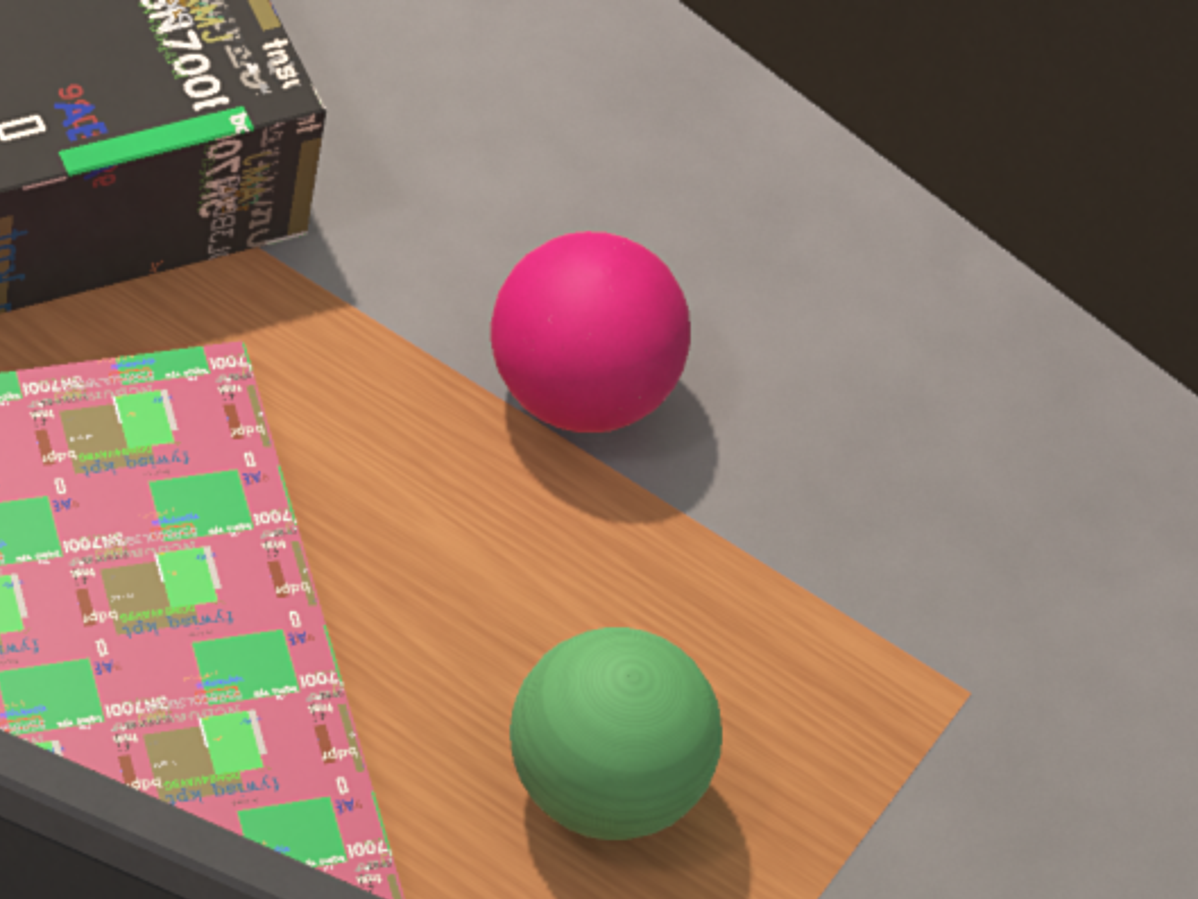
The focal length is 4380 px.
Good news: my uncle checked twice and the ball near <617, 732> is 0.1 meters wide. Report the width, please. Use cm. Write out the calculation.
True span = 10.0 cm (your figure)
Answer: 10.0 cm
